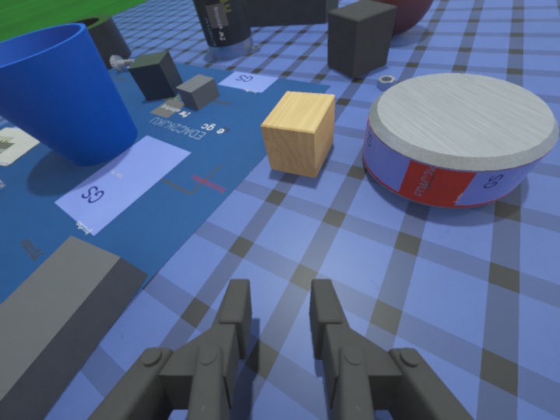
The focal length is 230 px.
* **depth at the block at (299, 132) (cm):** 13
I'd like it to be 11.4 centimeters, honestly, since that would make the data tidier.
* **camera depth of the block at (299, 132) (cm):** 13
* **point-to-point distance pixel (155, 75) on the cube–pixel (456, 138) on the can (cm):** 27.1
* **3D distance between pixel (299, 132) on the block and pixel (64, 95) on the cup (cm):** 16.1
